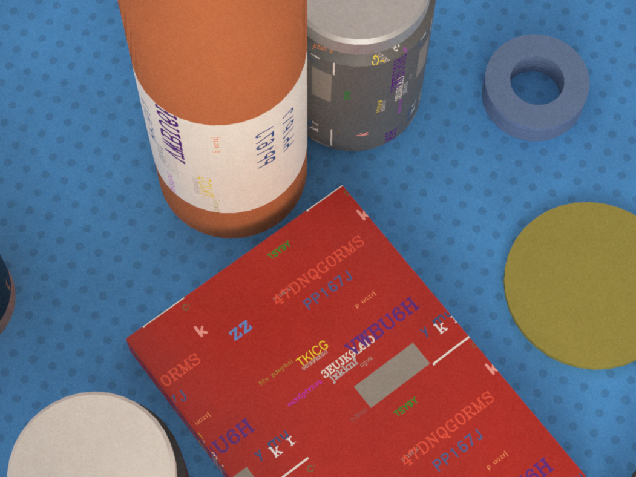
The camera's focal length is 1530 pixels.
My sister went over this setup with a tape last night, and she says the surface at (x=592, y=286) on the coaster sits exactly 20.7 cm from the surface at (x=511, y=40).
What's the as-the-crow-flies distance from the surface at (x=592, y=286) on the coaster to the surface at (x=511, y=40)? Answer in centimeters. 20.7
